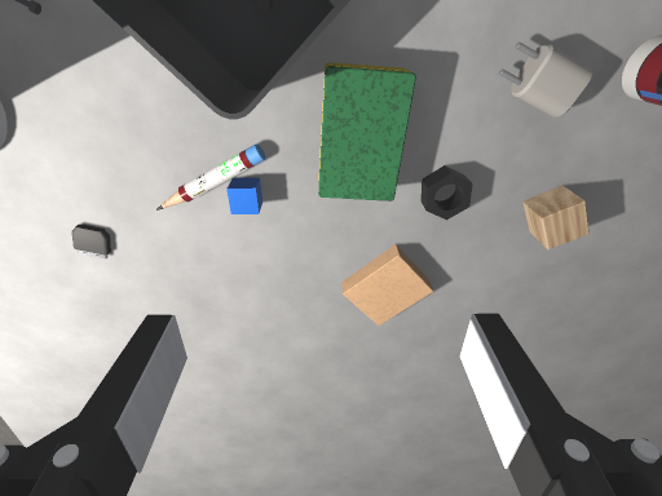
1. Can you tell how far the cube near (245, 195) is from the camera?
305 mm.
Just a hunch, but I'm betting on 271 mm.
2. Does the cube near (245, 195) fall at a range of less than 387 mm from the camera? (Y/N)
Y.
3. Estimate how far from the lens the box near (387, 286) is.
364 mm.
